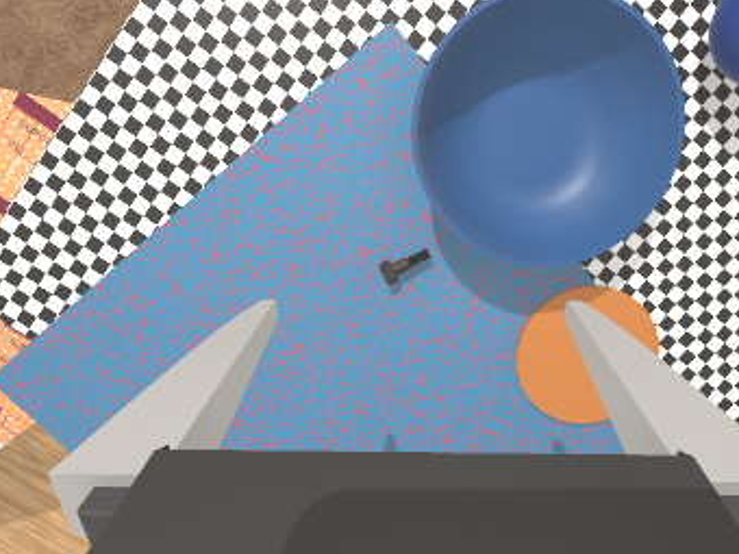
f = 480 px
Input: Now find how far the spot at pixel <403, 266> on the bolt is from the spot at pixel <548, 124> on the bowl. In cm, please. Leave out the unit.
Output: 11.7
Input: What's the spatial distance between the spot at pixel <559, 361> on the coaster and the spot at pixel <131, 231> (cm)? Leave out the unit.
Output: 27.3
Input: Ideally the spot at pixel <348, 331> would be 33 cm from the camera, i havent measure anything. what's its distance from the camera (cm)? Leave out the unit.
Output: 30.2
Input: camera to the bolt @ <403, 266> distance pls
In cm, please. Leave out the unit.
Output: 28.1
